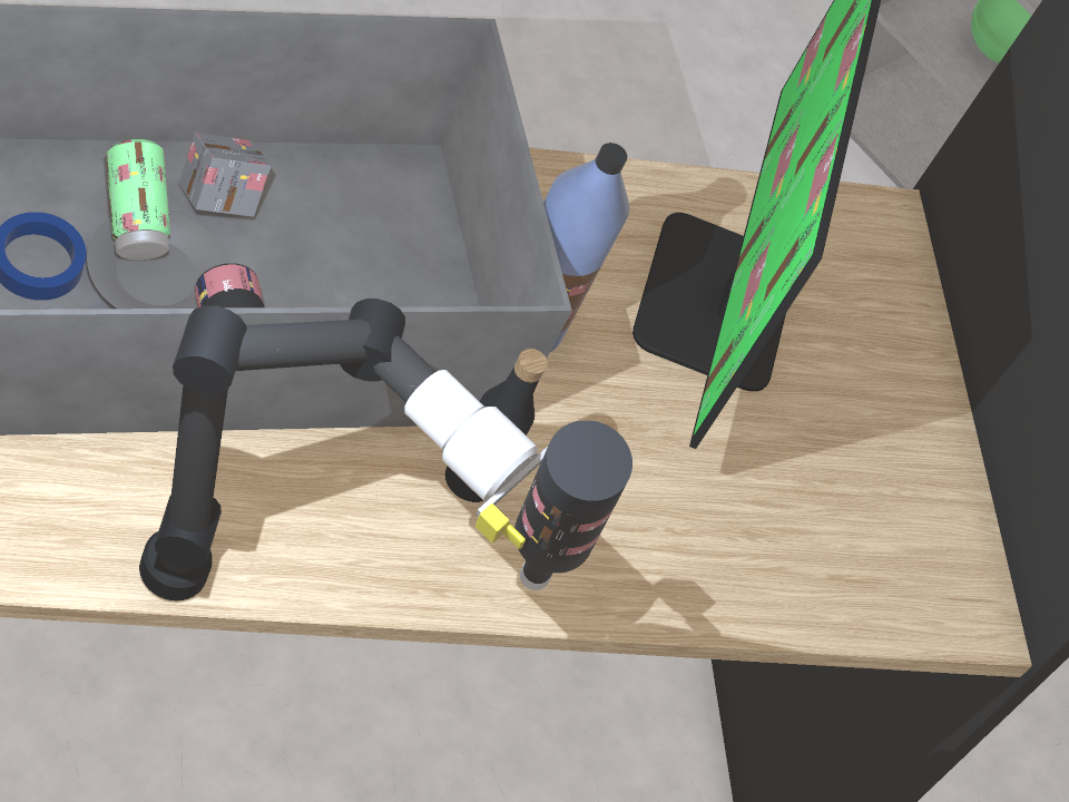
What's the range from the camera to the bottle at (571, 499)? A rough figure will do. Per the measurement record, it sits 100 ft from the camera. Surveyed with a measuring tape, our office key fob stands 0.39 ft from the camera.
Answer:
It looks closer to 7 ft, so I'd double-check that 100 ft.
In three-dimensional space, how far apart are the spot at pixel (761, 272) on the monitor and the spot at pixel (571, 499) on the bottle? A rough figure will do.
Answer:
About 2 ft.
